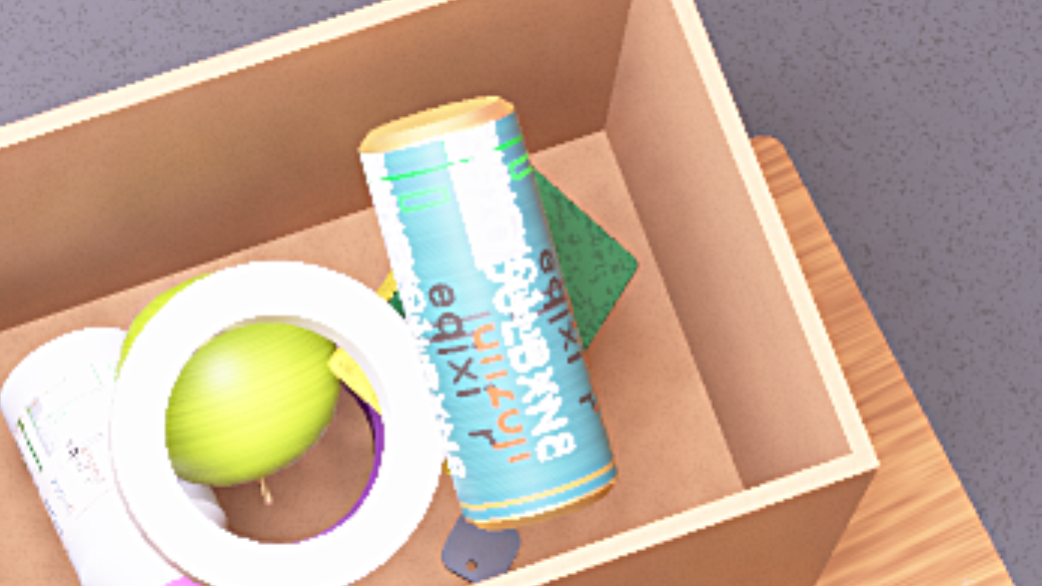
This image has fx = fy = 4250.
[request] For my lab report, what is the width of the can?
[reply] It measures about 0.05 meters.
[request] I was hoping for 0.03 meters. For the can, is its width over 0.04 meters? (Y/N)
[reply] Y
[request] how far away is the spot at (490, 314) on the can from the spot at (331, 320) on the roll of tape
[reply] It comes to 0.07 meters.
